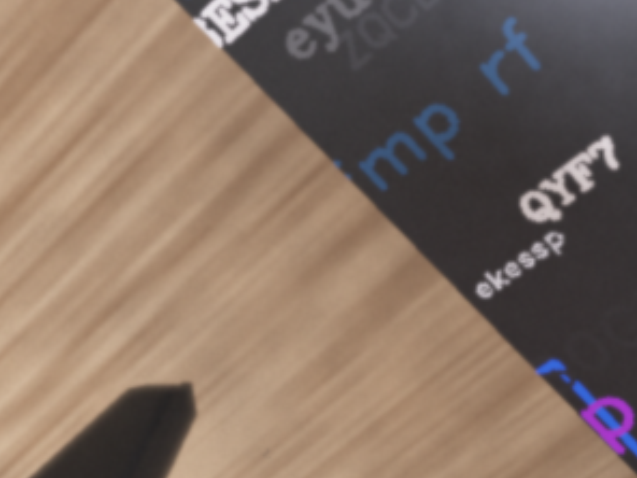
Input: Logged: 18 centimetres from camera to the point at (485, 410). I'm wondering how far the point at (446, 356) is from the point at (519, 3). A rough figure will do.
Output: 7 centimetres
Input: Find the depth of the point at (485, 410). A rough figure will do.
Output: 18 centimetres
